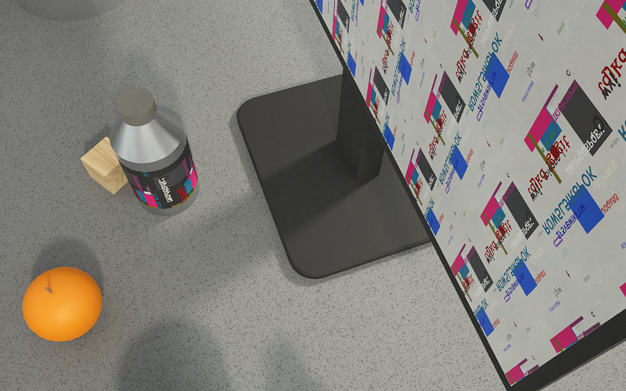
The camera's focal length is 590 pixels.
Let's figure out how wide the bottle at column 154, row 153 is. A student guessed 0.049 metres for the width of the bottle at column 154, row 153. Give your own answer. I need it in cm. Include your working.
Distance ≈ 51.0 cm
Endpoints: (121, 166), (186, 135)
Apparent span = √((186 - 121)² + (166 - 135)²) = 72 px
Physical span = distance × apparent span / focal length = 51.0 × 72 / 590 = 6.2 cm
